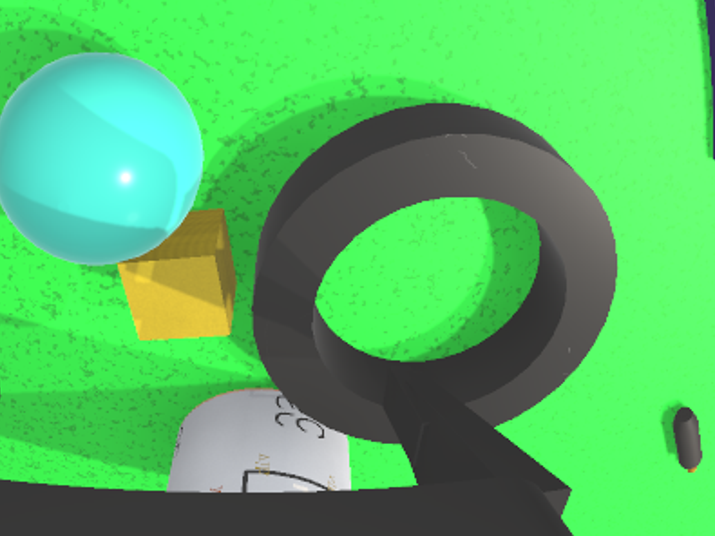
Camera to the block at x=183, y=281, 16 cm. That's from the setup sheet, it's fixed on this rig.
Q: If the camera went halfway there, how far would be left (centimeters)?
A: 8 cm
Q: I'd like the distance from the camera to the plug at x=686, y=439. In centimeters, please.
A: Around 24.8 cm
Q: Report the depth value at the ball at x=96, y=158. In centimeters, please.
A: Around 11.5 cm
